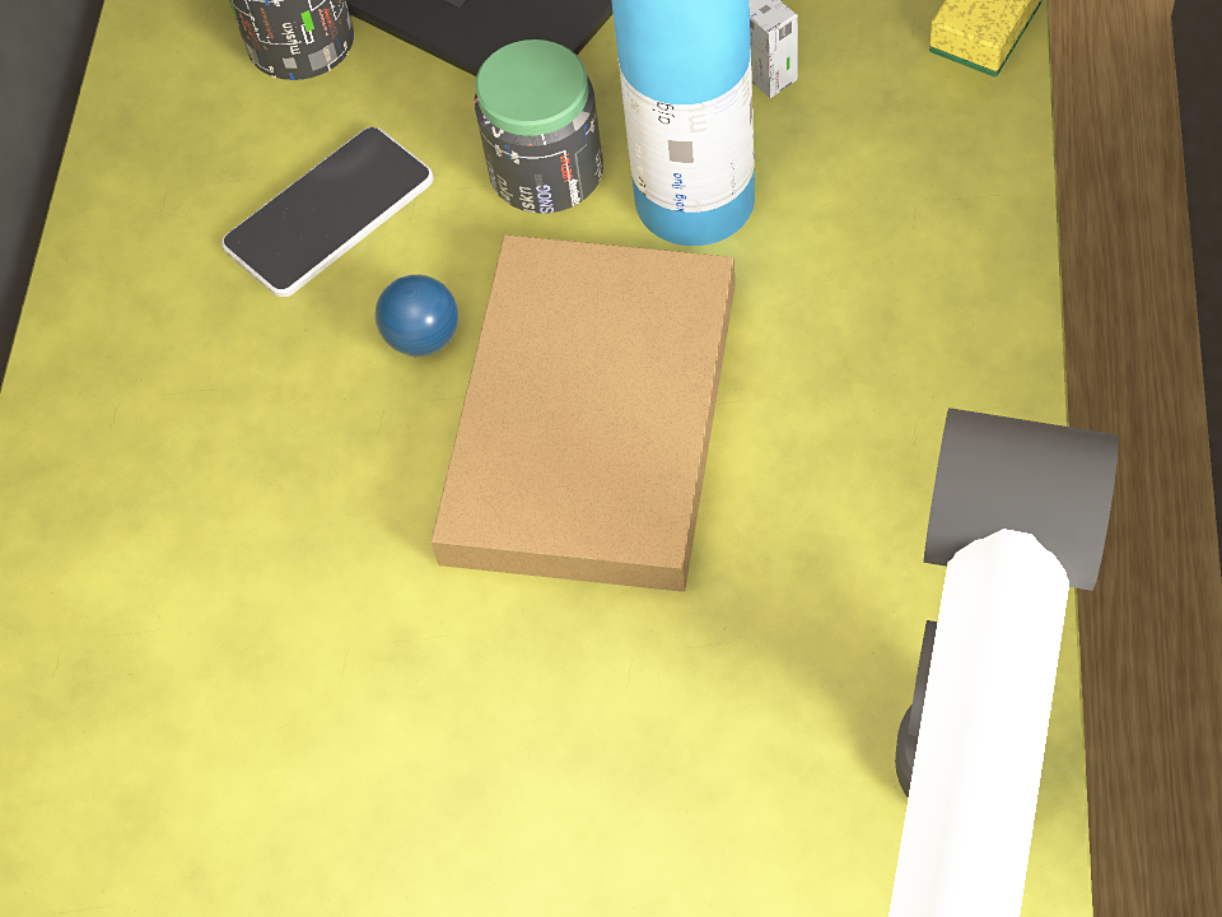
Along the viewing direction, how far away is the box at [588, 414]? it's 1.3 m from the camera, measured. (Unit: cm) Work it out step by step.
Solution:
Depth = 130.0 cm (given)
There's nothing to calculate: the depth is 130.0 cm.
